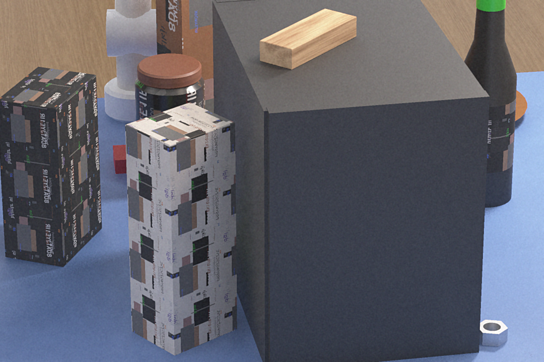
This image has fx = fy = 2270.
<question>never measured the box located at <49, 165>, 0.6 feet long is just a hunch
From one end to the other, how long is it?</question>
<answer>Looks like 0.7 feet.</answer>
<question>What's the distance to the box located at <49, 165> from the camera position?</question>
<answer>That's 7.3 feet.</answer>
